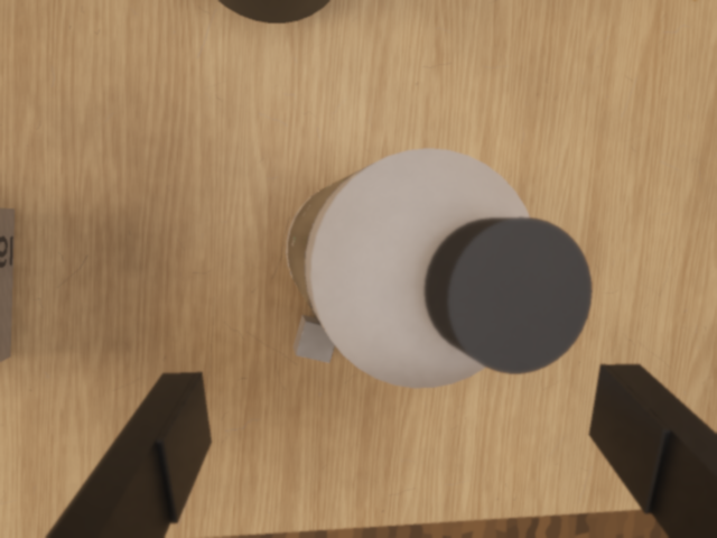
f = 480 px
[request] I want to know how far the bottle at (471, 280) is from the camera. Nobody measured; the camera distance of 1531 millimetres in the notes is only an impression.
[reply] around 88 millimetres
